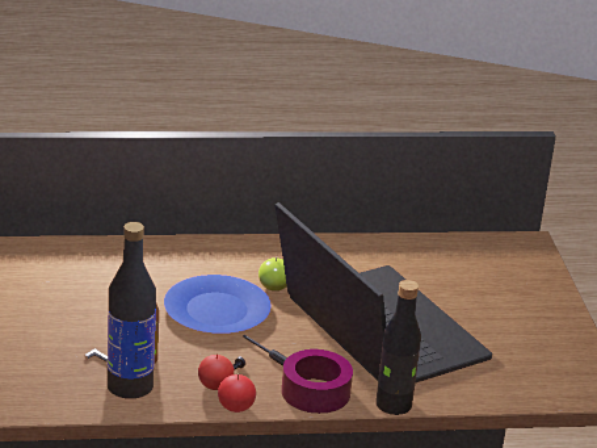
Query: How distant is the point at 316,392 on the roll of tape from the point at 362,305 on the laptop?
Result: Roughly 0.16 meters.
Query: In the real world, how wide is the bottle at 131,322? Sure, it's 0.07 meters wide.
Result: 0.07 meters
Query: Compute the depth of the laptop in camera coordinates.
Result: Depth: 2.63 meters.
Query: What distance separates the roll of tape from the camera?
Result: That's 2.6 meters.
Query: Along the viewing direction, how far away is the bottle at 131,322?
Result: 2.55 meters.
